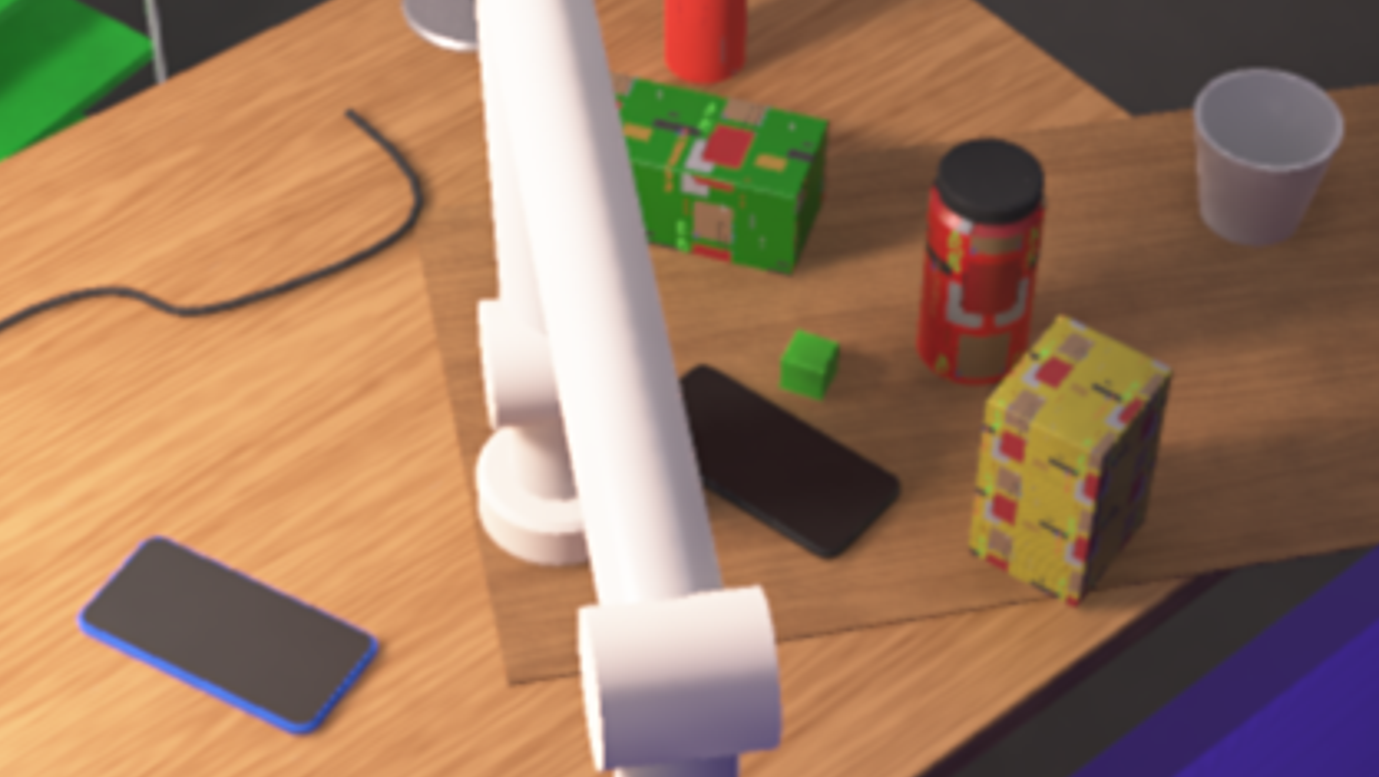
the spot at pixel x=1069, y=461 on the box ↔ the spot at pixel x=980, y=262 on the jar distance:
0.5 feet.
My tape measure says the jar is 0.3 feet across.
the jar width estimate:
0.3 feet.
